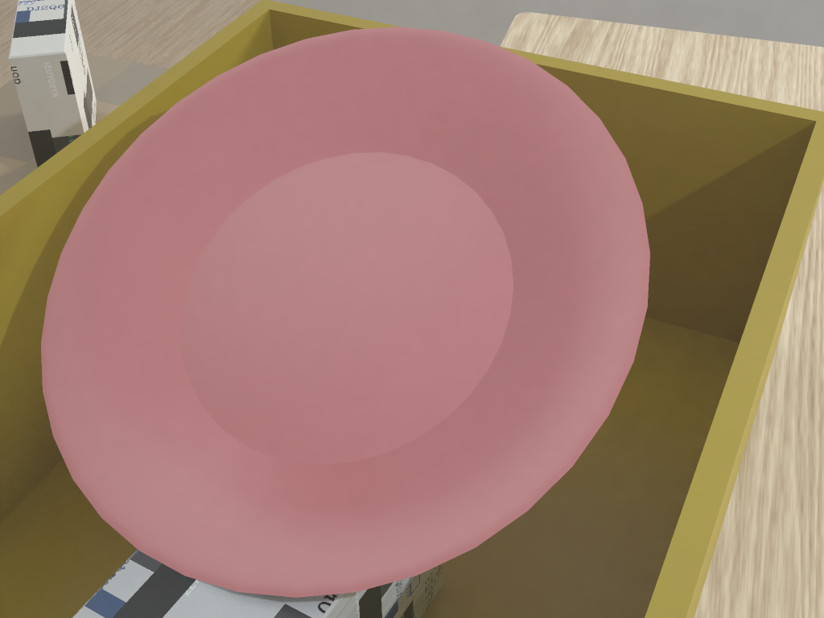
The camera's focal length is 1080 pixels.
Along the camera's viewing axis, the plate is 14 inches out.
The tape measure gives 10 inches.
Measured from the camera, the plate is 10 inches away.
